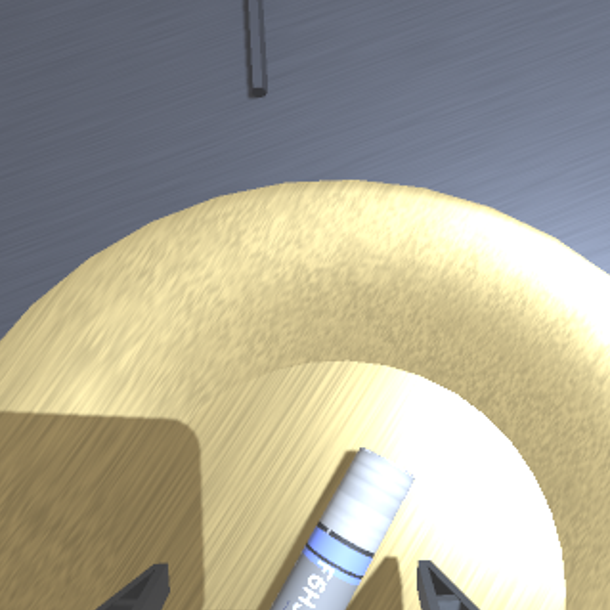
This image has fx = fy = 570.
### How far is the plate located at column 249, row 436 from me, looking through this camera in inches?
5.3

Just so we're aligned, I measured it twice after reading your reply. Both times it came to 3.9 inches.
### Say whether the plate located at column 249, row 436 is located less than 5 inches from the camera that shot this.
yes

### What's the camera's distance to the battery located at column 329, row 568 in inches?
3.2

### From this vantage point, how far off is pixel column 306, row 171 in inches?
4.6

